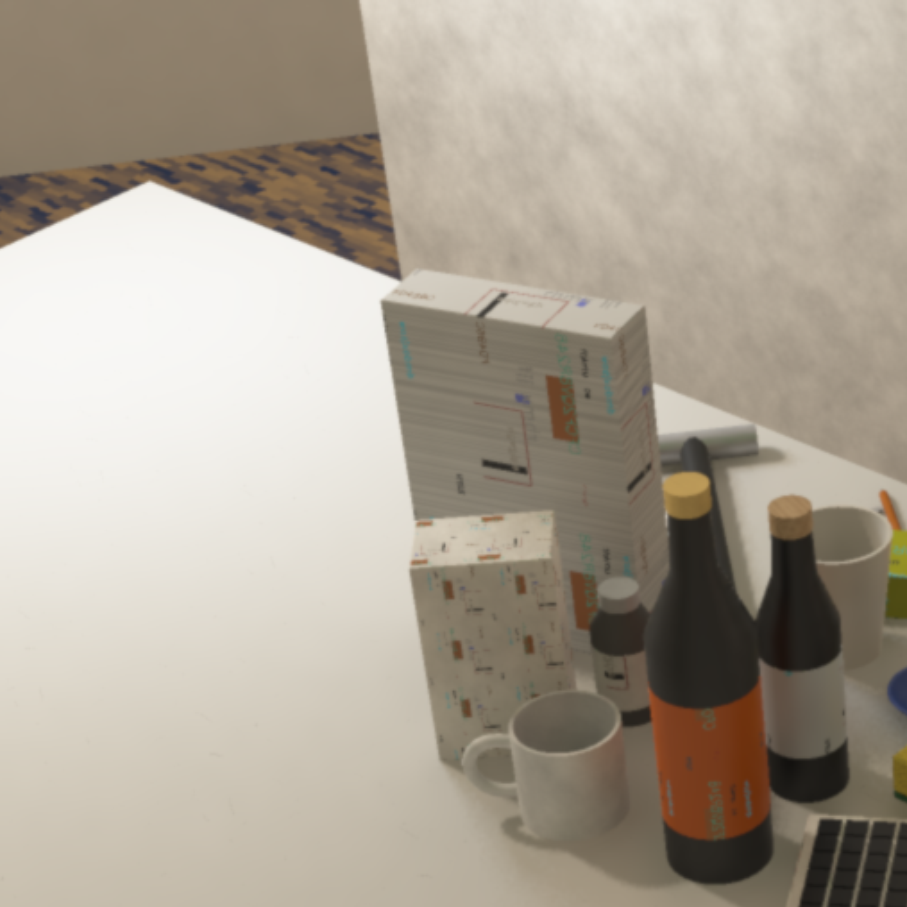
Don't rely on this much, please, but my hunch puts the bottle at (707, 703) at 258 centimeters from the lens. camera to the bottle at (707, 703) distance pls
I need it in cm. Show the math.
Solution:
Actual size ≈ 7.5 cm
Endpoints: (648, 684), (760, 672)
Apparent size = √((760 - 648)² + (684 - 672)²) = 113 px
Focal length ≈ 2880 px
Distance from the camera = focal length · actual size / apparent size = 2880 · 7.5 / 113 = 191.2 cm
